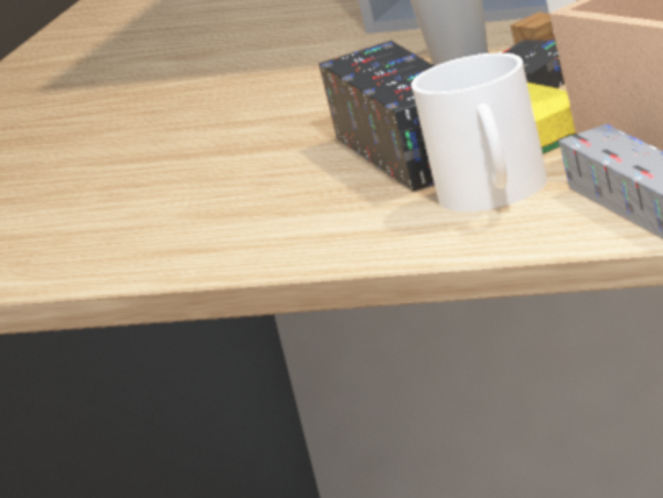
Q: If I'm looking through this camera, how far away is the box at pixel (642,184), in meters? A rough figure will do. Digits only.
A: 2.8
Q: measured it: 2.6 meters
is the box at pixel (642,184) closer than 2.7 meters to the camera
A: Yes
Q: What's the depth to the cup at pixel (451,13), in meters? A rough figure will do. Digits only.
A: 3
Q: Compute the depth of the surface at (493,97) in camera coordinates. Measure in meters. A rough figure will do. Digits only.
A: 2.7
